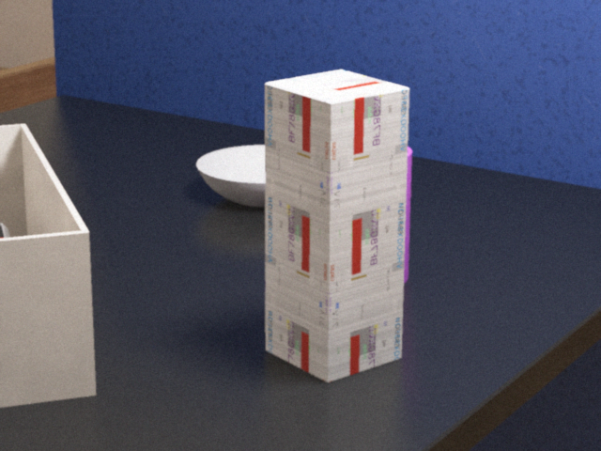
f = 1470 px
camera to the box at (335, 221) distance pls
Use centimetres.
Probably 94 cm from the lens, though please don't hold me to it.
approx. 101 cm

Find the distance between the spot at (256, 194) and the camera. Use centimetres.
approx. 139.7 cm

